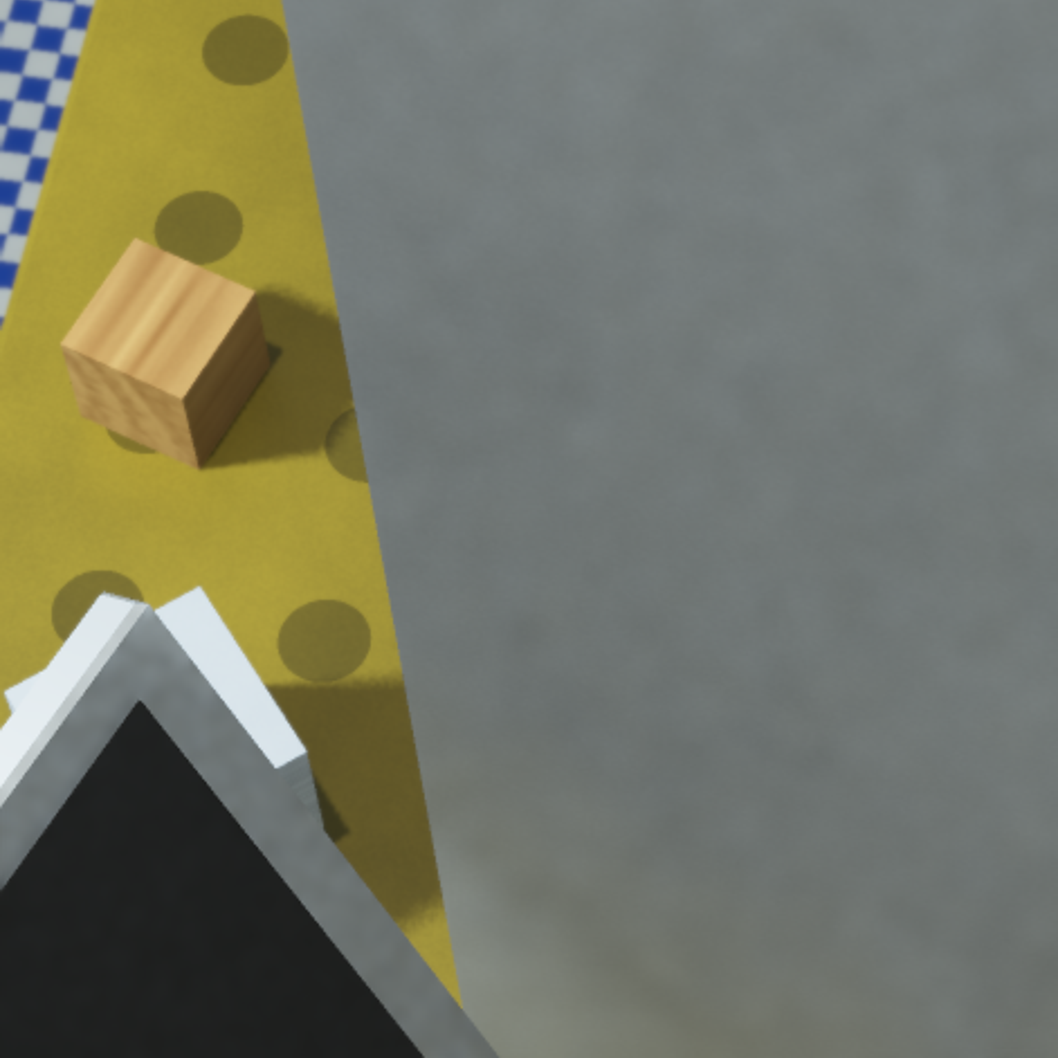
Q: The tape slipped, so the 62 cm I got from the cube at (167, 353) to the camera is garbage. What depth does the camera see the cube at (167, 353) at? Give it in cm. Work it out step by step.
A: True size ≈ 3.3 cm
Edge pixels: (81, 314), (251, 392)
Size in pixels = √((251 - 81)² + (392 - 314)²) = 187 px
Focal length ≈ 4570 px
Distance = focal length × true size / size in pixels = 4570 × 3.3 / 187 = 80.6 cm
